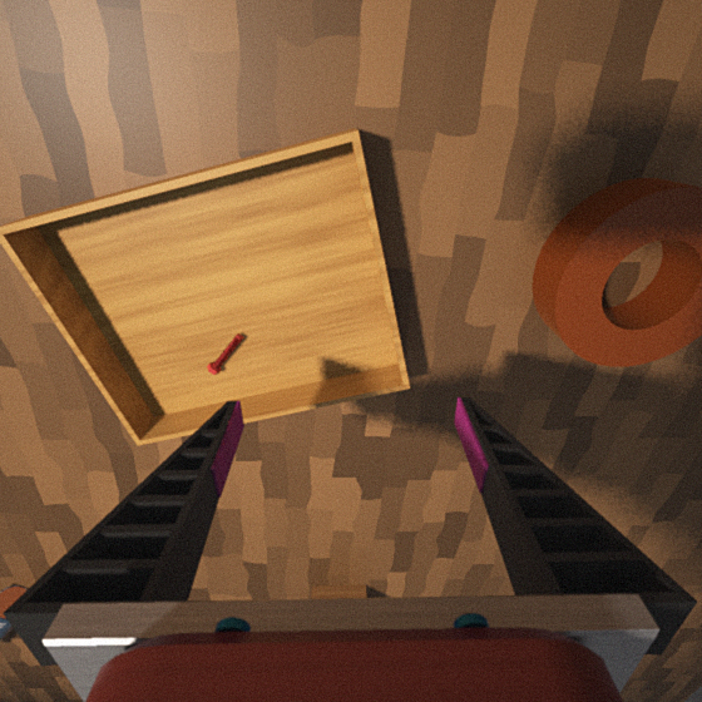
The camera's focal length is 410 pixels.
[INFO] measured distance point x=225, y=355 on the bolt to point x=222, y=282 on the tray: 2.8 centimetres
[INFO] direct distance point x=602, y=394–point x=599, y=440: 2.9 centimetres
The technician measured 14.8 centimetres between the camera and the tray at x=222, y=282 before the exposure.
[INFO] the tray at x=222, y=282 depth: 14.8 centimetres
